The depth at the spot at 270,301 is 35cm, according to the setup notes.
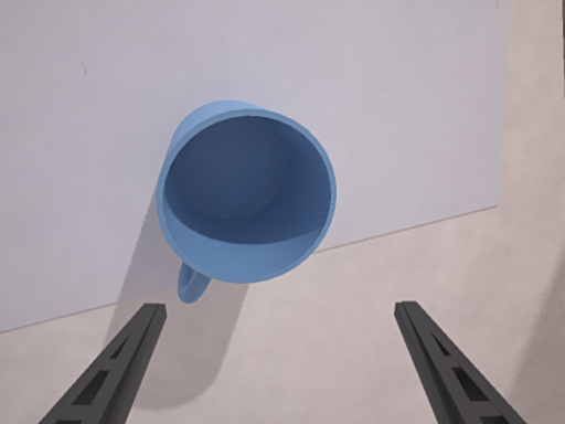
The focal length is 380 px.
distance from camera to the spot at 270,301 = 35cm
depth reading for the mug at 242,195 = 30.5cm
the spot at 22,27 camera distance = 24.1cm
